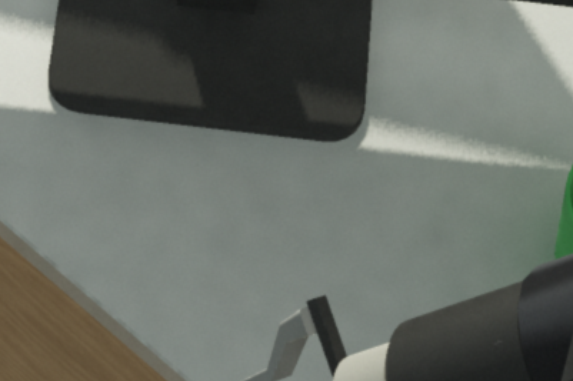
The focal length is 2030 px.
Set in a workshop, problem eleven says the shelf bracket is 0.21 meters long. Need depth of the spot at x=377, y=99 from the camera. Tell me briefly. That's 1.42 meters.
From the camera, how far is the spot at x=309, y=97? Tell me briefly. Roughly 1.4 meters from the viewpoint.
